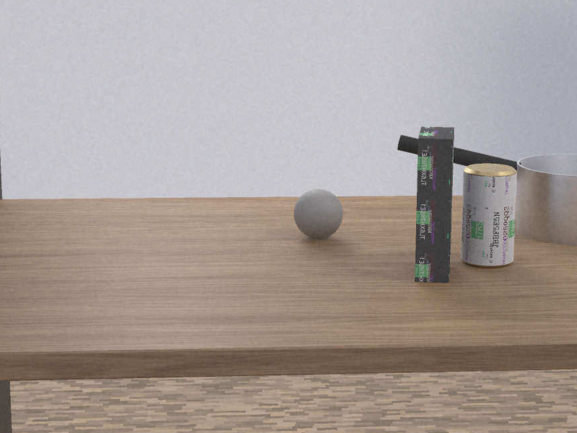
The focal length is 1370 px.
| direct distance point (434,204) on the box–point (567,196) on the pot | 0.27 m |
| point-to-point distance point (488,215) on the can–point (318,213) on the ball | 0.25 m |
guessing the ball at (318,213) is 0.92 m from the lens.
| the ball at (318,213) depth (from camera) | 1.81 m |
